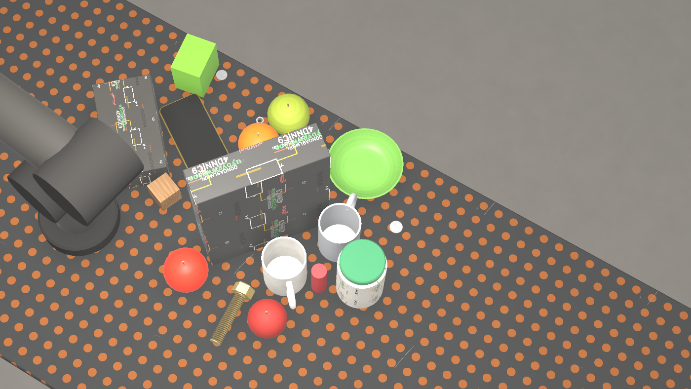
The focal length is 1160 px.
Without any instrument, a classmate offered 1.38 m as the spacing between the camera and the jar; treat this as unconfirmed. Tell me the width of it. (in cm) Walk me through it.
Depth ≈ 179.4 cm
Opposite edges: (336, 272), (385, 275)
Apparent span = √((385 - 336)² + (275 - 272)²) = 49 px
True span = depth × apparent span / focal length = 179.4 × 49 / 1160 = 7.6 cm
